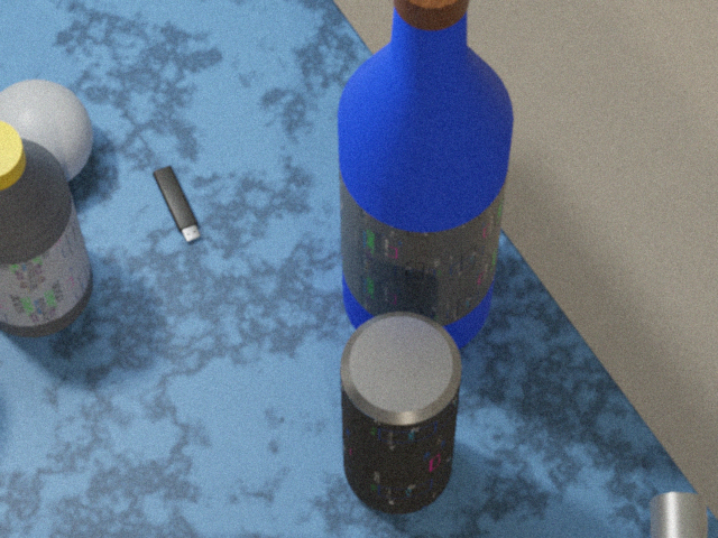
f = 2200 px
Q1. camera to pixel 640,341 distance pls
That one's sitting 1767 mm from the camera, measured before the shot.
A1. 1767 mm

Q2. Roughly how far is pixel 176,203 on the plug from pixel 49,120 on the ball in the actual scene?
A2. Approximately 81 mm

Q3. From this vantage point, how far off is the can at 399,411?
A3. Approximately 946 mm

